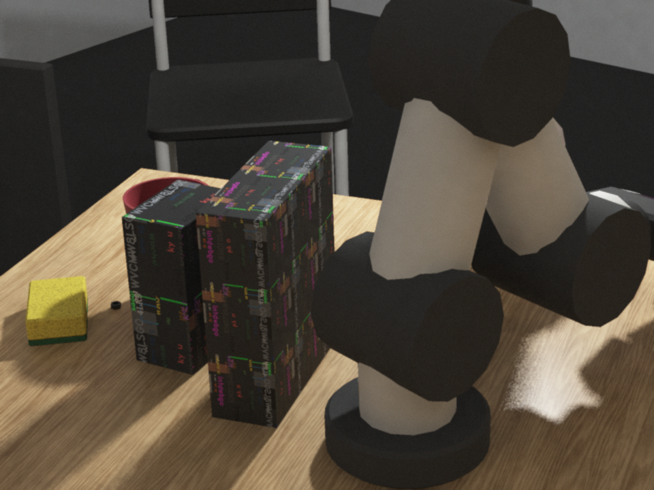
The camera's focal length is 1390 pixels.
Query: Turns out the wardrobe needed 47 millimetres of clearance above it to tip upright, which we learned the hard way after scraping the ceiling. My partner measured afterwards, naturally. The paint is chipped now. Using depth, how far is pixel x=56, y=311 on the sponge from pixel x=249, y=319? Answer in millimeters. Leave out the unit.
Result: 268
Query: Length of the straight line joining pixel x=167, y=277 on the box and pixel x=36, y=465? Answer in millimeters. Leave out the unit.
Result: 203
